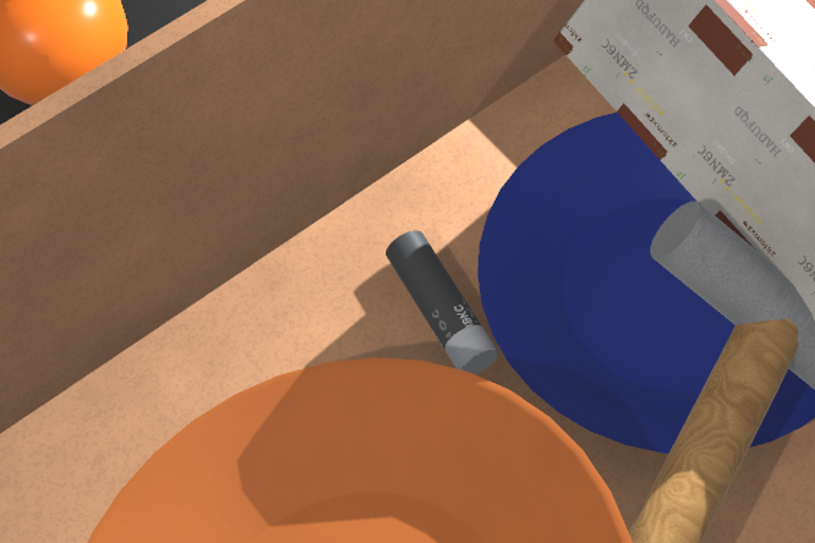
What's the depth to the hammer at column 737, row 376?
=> 0.665 meters
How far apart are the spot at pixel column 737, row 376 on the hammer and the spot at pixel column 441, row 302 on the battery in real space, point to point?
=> 0.134 meters
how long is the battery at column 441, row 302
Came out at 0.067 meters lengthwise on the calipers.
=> 0.067 meters
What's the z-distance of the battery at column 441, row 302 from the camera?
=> 0.744 meters
